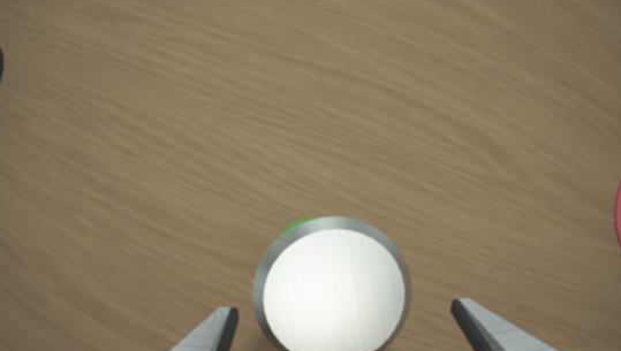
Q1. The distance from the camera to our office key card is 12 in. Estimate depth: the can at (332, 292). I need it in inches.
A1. 4.1

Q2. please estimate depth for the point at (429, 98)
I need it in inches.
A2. 10.1

